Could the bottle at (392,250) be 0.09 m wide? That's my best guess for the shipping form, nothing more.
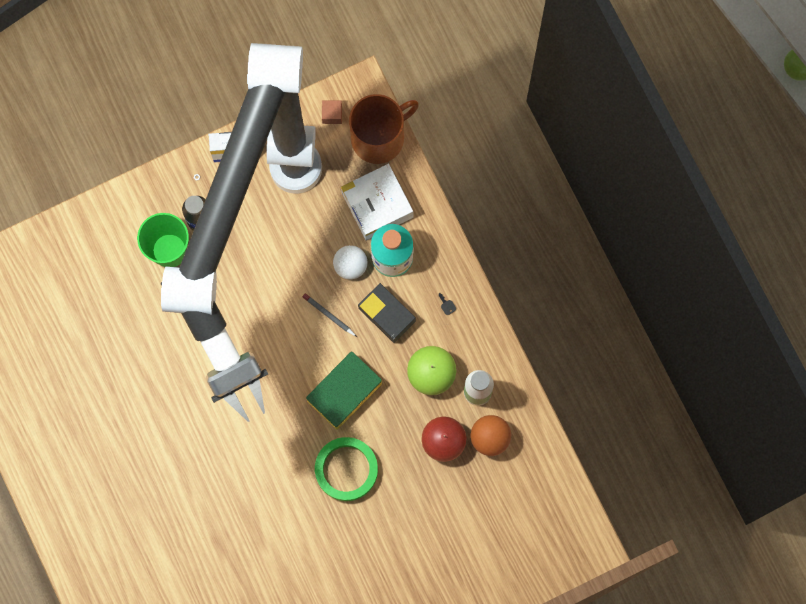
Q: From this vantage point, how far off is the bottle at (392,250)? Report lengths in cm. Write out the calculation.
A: Real span ≈ 6.7 cm
Endpoints: (371, 250), (412, 250)
Span in the image = 412 − 371 = 41 px
Focal length ≈ 2190 px
Depth = focal length × real span / span in the image = 2190 × 6.7 / 41 = 357.9 cm
